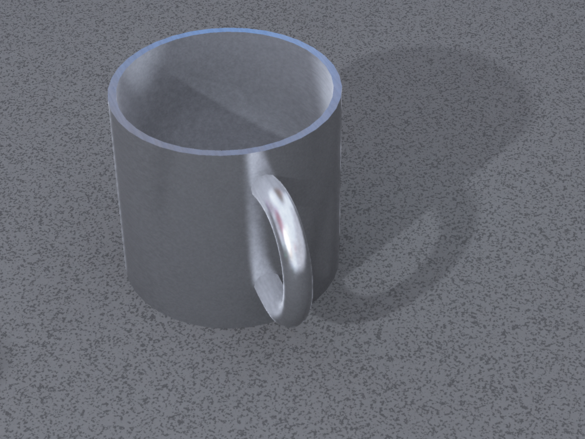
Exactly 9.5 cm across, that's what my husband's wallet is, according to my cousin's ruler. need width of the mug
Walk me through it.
Depth ≈ 51.3 cm
Endpoints: (116, 178), (340, 178)
Span in the image = 340 − 116 = 224 px
Focal length ≈ 1410 px
Real span = depth × span in the image ÷ focal length = 51.3 × 224 ÷ 1410 = 8.1 cm
